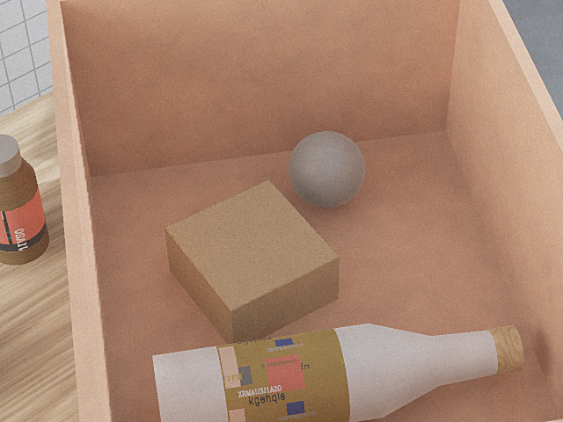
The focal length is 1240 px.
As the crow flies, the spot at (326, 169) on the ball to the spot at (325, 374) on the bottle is 18.6 cm.
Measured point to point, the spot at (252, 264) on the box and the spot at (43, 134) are 25.5 cm apart.
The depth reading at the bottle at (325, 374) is 75.6 cm.
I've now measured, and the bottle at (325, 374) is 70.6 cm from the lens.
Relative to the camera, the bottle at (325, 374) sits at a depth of 70.6 cm.
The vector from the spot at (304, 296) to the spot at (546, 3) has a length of 150 cm.
